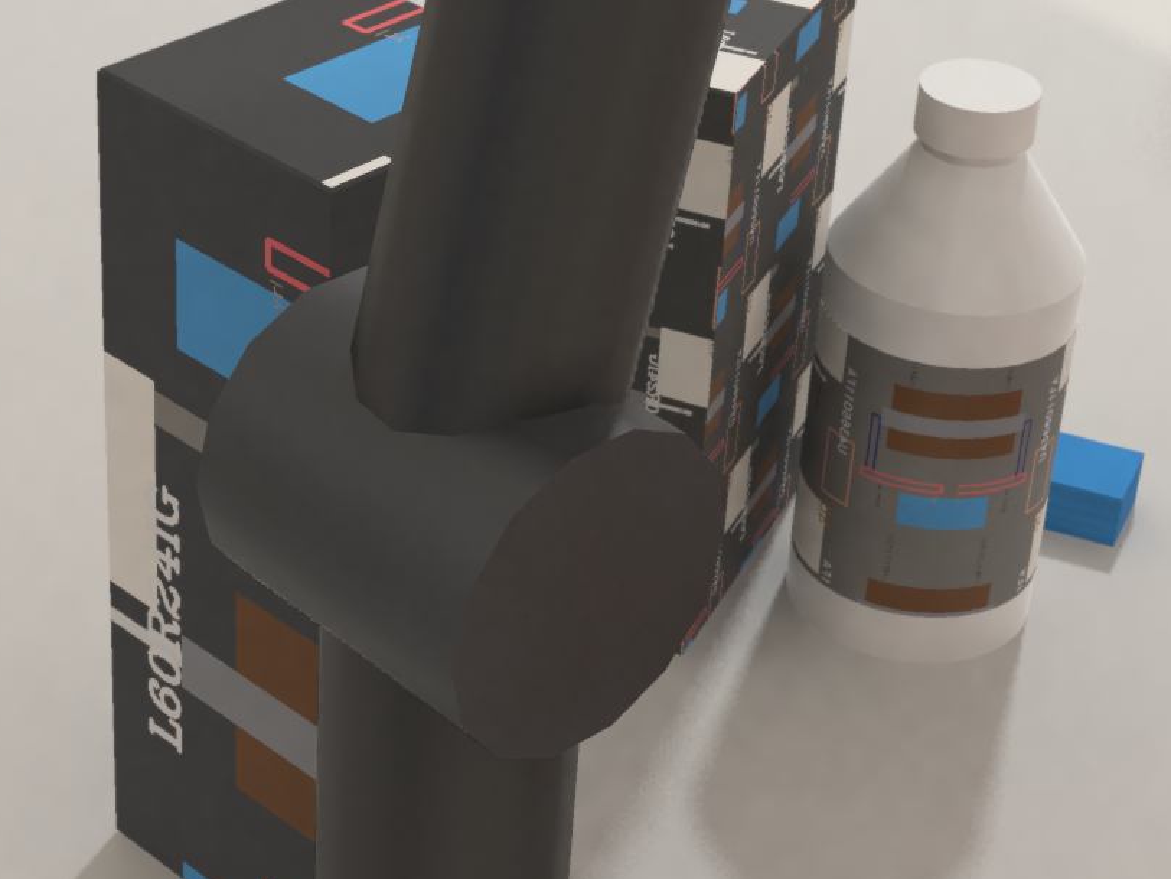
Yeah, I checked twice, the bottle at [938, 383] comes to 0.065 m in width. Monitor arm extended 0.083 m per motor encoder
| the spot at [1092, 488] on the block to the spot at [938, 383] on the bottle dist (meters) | 0.112 |
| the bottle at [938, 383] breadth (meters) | 0.065 |
